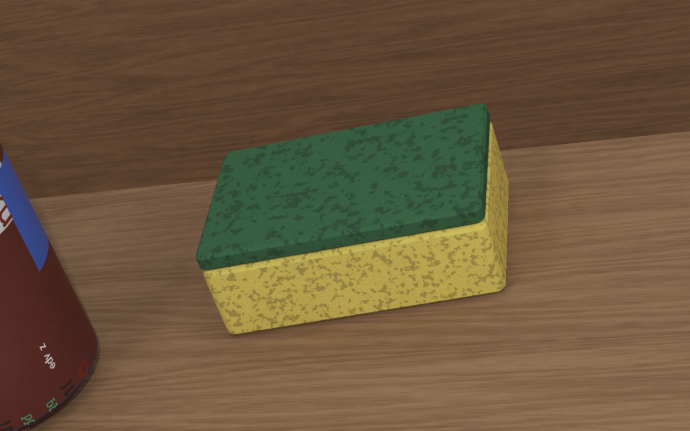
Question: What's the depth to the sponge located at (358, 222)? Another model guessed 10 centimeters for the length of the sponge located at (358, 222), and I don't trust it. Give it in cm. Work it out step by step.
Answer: Actual size ≈ 10.7 cm
Endpoints: (196, 252), (508, 194)
Size in pixels = √((508 − 196)² + (252 − 194)²) = 317 px
Focal length ≈ 1570 px
Distance from the camera = focal length × actual size / size in pixels = 1570 × 10.7 / 317 = 53.0 cm
